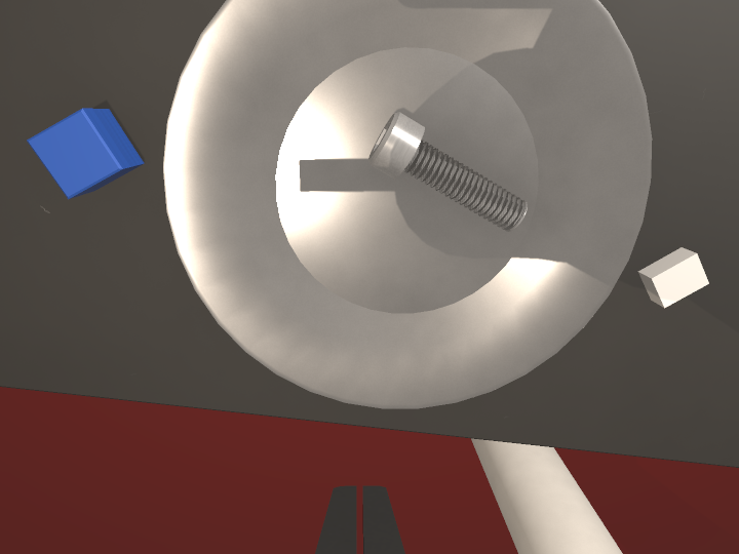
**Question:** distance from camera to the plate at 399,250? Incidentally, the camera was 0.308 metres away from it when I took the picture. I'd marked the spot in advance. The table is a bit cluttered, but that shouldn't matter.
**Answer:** 0.308 metres

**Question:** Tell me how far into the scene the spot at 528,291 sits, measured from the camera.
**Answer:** 0.314 metres

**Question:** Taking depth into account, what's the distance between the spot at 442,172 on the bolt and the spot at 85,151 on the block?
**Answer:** 0.179 metres

